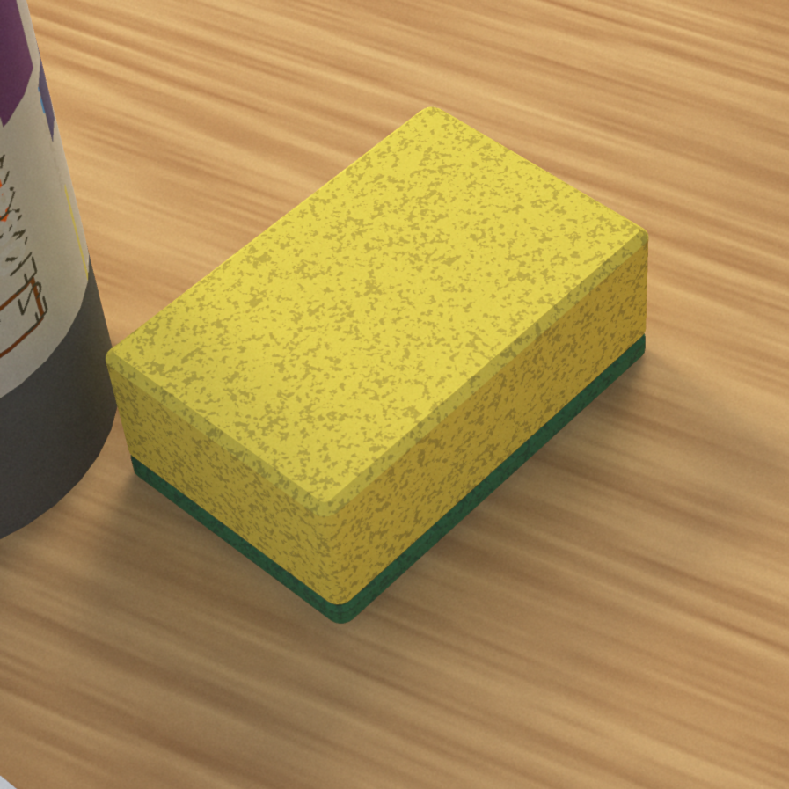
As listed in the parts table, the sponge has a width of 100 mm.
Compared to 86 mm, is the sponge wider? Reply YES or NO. YES.
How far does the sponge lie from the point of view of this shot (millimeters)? It's 603 mm away.
